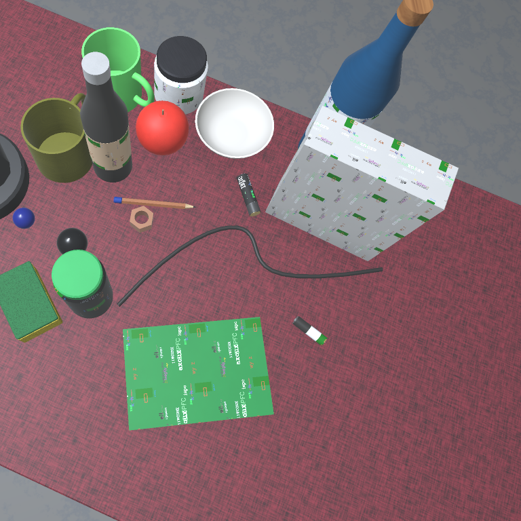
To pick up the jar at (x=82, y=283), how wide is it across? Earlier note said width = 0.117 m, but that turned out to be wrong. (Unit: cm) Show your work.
Depth ≈ 55.7 cm
Endpoints: (64, 300), (103, 266)
Apparent size = √((103 - 64)² + (300 - 266)²) = 52 px
Focal length ≈ 480 px
Actual size = depth × apparent size / focal length = 55.7 × 52 / 480 = 6.0 cm
